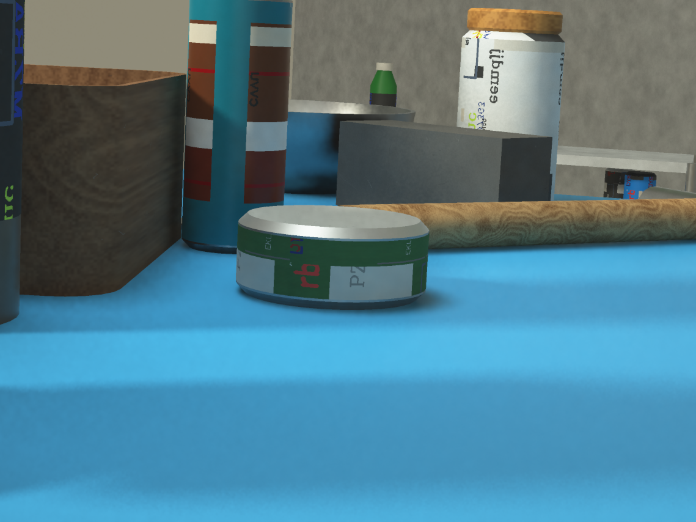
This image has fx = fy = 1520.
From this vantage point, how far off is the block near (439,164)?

0.953 m.

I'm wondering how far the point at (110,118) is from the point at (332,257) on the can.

0.111 m.

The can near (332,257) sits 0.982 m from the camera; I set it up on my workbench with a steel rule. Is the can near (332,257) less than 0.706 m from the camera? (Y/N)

N.

